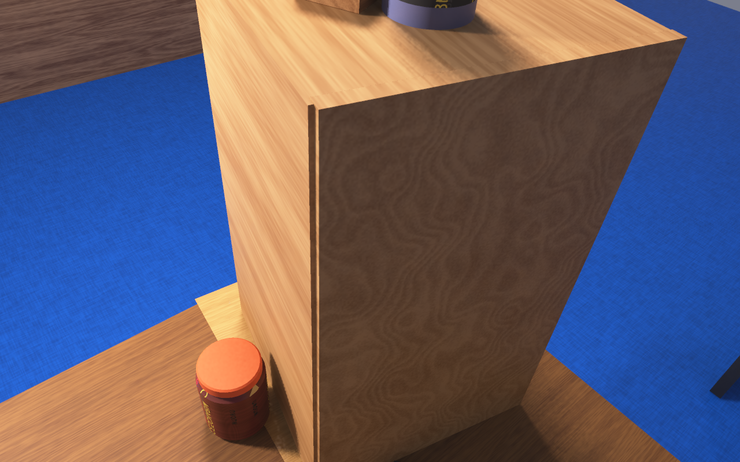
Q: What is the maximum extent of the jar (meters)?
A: approximately 0.123 m
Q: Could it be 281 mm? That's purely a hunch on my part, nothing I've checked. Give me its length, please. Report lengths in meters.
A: approximately 0.123 m
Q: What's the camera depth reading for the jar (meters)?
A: approximately 0.612 m
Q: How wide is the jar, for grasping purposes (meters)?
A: approximately 0.073 m
